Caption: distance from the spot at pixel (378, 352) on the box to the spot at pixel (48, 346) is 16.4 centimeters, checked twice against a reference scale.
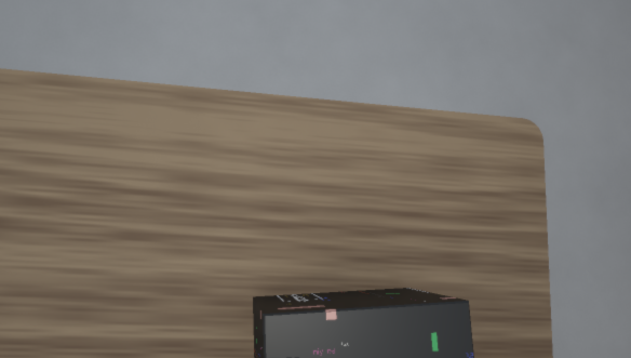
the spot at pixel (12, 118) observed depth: 24.5 centimeters.
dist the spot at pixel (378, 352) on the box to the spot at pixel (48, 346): 16.4 centimeters.
